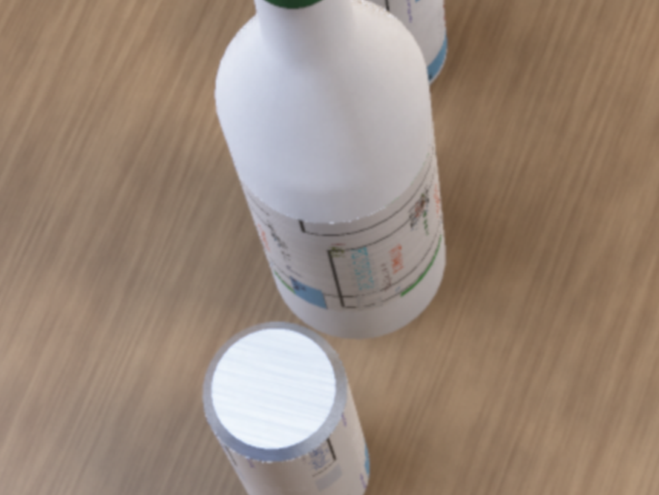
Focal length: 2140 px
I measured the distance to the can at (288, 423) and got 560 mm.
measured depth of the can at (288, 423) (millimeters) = 560
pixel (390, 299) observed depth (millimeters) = 636
